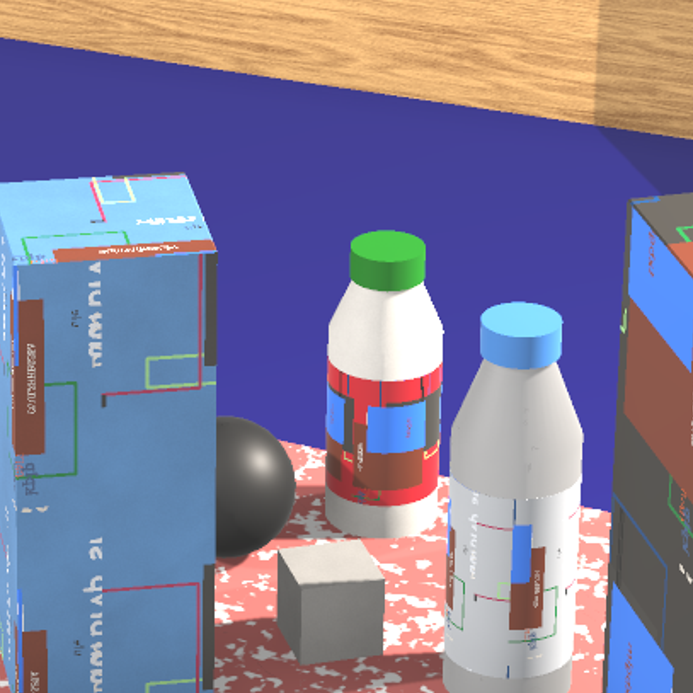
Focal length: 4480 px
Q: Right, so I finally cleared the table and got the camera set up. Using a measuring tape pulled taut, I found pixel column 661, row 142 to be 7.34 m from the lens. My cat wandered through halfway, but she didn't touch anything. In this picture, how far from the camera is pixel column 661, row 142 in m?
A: The camera is 7.34 m from pixel column 661, row 142.
